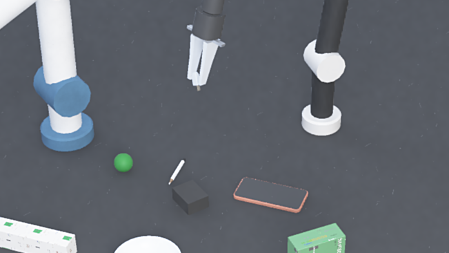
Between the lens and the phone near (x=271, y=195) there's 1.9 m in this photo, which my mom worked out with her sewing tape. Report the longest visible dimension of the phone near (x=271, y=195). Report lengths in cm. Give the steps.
Depth ≈ 190.0 cm (your figure)
Edge pixels: (237, 187), (304, 202)
Span in pixels = √((304 − 237)² + (202 − 187)²) = 69 px
Focal length ≈ 1120 px
Real span = depth × span in pixels ÷ focal length = 190.0 × 69 ÷ 1120 = 11.7 cm
